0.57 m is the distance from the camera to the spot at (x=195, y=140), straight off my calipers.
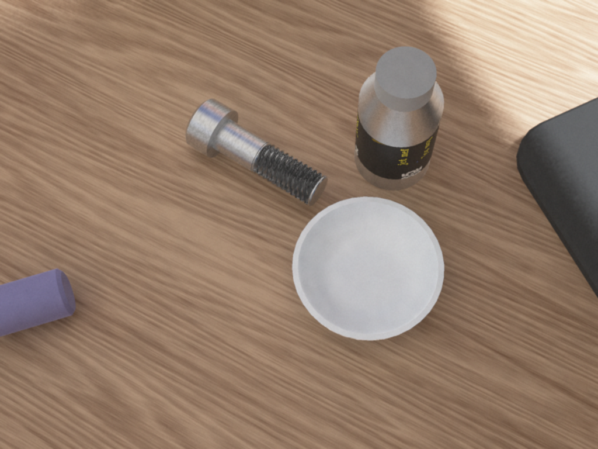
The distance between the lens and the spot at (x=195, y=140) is 0.57 m.
